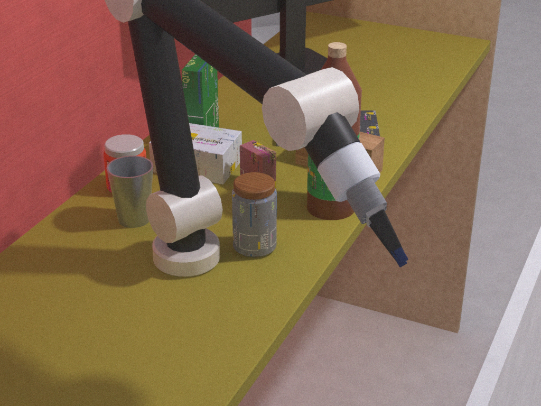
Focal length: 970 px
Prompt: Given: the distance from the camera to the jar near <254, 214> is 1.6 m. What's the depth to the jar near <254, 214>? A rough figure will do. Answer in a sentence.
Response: It's 1.6 m away.

